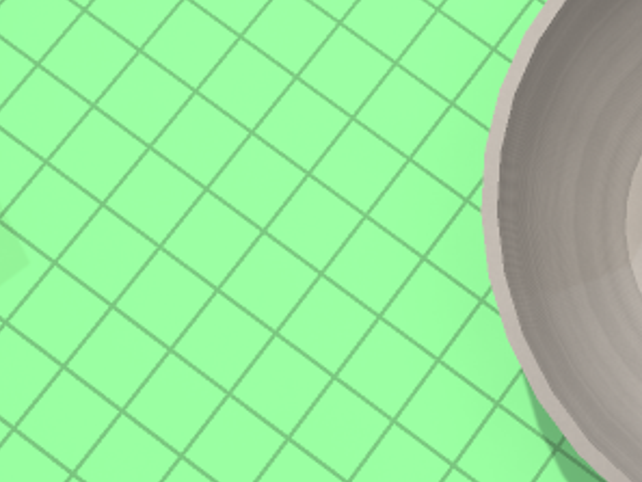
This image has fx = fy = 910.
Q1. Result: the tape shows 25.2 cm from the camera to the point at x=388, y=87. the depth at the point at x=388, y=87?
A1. 25.2 cm

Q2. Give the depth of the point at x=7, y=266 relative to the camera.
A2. ~26.6 cm

